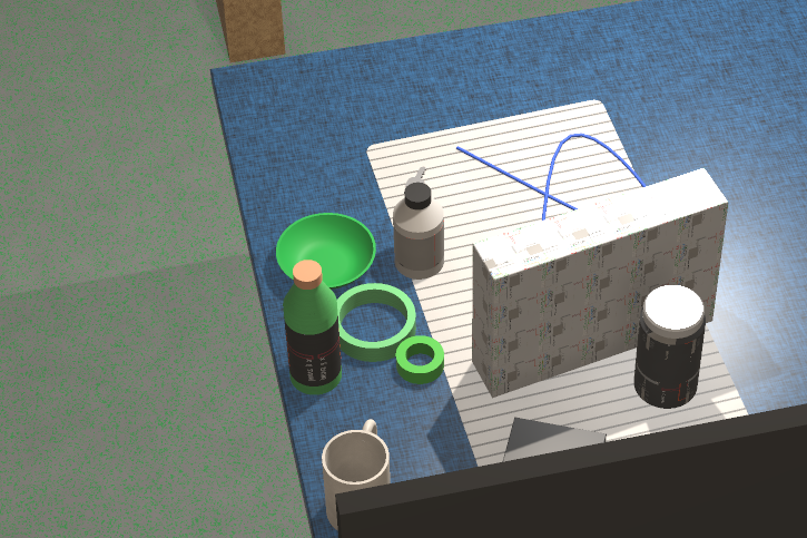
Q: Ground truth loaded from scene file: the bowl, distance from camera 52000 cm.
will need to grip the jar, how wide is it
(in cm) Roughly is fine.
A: 7 cm.
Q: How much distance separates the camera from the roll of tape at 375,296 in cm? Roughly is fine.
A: 240 cm.
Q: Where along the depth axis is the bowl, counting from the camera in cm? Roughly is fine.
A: Roughly 246 cm. The 52000 cm figure must have the wrong number or unit.
